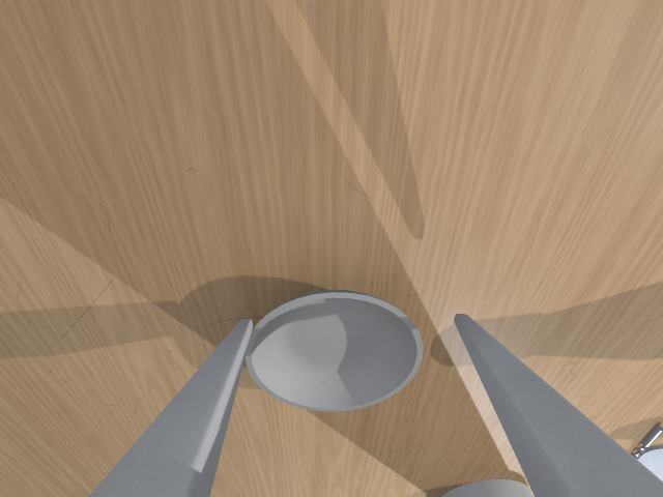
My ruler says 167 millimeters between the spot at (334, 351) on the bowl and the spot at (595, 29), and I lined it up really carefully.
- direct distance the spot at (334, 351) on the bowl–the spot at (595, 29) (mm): 167
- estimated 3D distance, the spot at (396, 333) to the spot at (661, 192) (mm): 129
